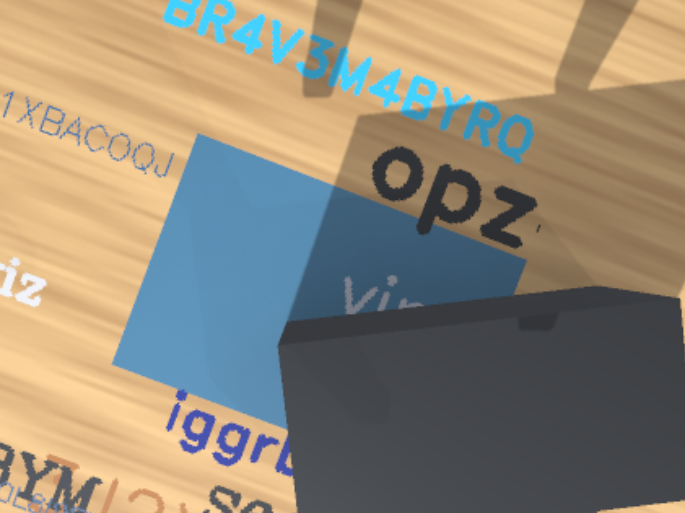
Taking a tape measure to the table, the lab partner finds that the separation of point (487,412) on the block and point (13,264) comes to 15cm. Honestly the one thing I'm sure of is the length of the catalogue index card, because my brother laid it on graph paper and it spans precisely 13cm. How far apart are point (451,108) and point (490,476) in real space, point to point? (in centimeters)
11.2 centimetres
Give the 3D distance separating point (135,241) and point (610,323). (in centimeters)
14 centimetres
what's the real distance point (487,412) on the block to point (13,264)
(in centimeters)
15 centimetres
